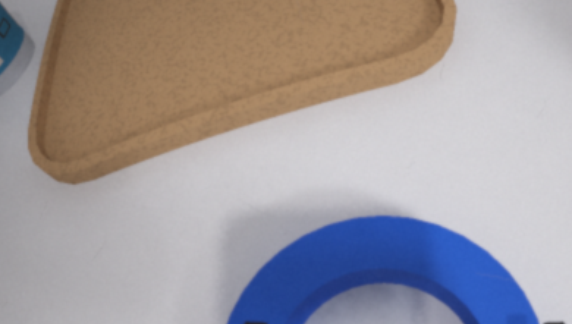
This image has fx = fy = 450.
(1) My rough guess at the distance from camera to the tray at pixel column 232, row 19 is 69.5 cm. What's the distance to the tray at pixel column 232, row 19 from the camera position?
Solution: about 25.7 cm
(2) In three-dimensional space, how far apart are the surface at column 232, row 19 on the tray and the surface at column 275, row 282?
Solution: about 16.5 cm
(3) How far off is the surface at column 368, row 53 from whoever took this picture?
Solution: about 22.2 cm
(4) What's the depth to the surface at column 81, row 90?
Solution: about 26.2 cm
